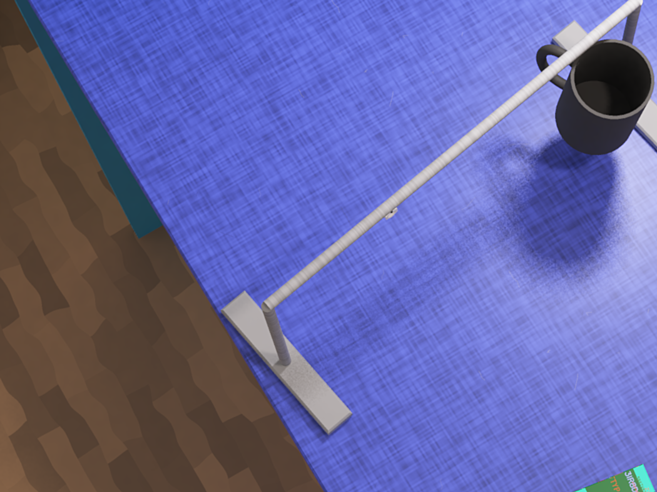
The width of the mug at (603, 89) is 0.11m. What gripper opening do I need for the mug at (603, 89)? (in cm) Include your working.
Real span = 11.0 cm (as stated)
There's nothing to calculate: the width is 11.0 cm.
